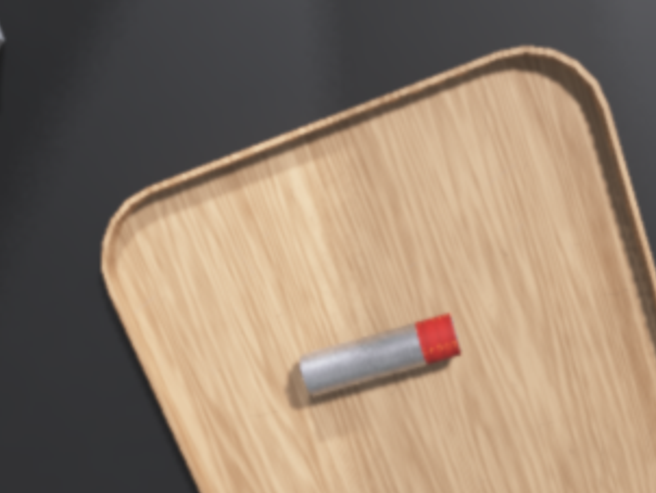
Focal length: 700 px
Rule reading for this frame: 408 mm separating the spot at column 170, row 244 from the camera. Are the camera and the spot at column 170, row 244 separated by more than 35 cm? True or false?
True
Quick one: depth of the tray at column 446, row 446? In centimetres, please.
39.3 cm
